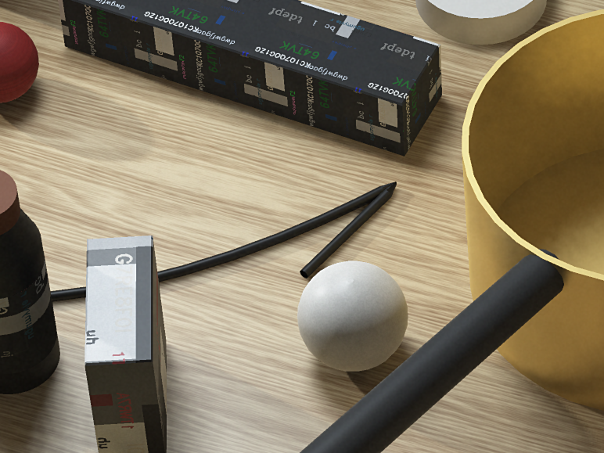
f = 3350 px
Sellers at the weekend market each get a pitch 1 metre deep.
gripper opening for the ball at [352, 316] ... 0.05 metres.
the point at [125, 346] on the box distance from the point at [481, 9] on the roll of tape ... 0.31 metres.
